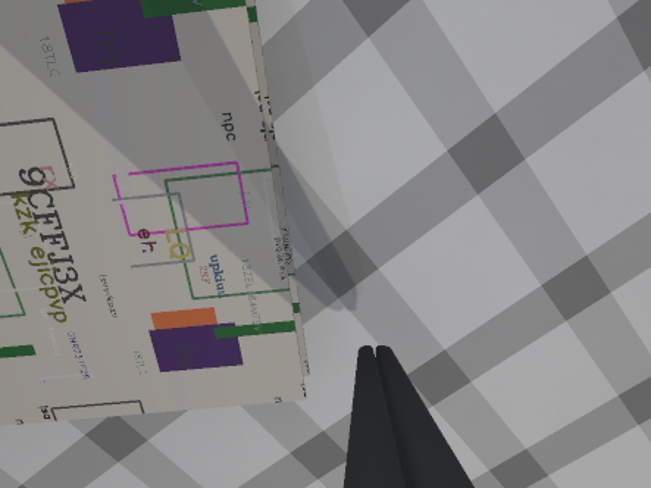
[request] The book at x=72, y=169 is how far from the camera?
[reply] 0.089 m
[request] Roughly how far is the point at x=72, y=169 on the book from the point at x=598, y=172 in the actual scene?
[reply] 0.124 m
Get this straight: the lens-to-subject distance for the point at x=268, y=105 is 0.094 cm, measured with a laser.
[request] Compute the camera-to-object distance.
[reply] 0.094 cm can't be right. It looks like about 0.094 m.
